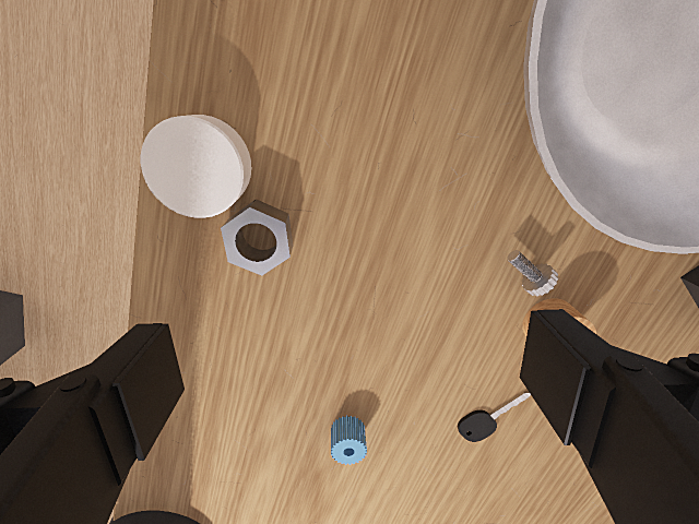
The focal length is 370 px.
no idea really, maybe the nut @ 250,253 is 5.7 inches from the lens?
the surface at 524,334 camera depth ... 9.4 inches
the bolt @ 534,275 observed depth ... 8.1 inches
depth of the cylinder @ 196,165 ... 6.6 inches
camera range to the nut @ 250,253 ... 7.8 inches
